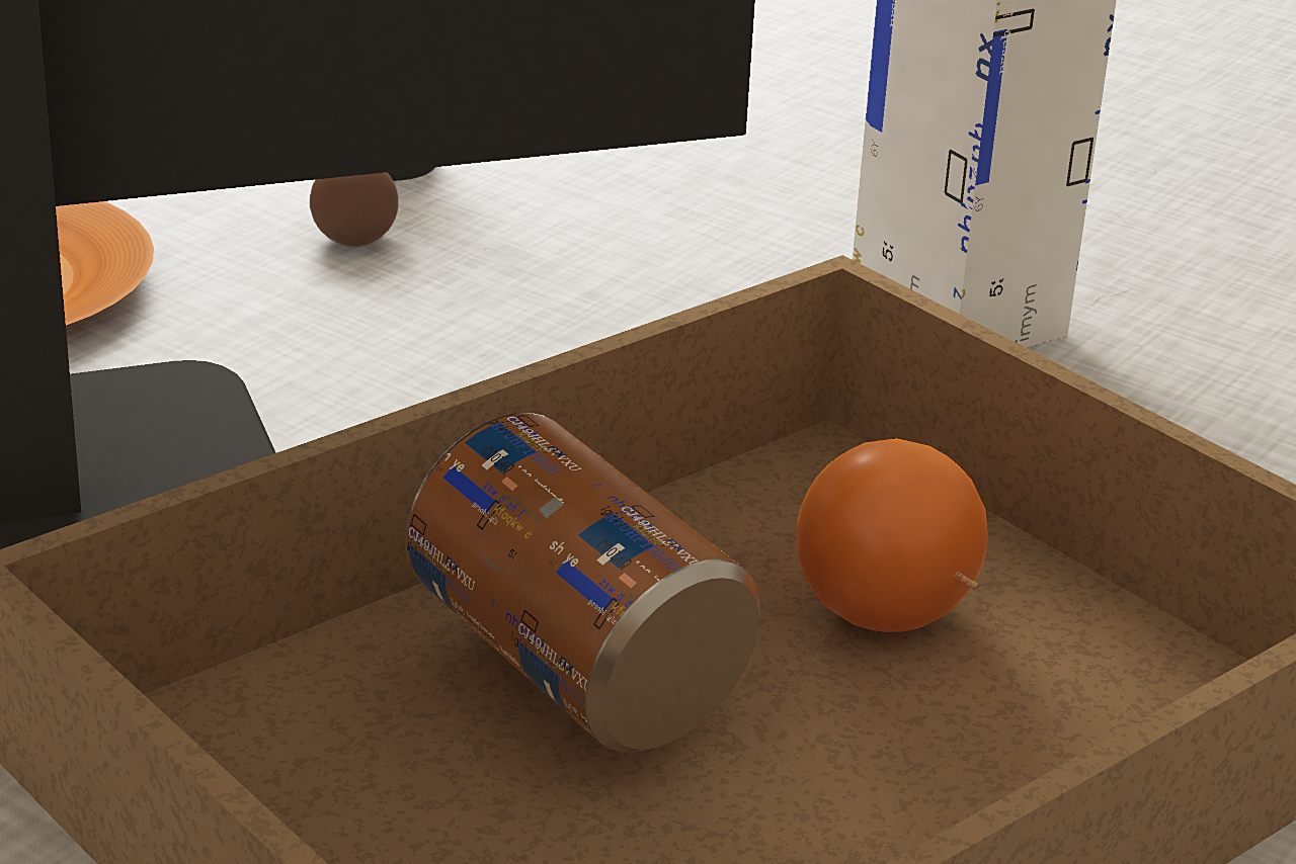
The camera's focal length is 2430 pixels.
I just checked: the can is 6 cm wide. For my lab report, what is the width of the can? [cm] 6 cm wide.
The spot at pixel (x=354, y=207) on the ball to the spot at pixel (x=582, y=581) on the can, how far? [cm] I get 34.6 cm.
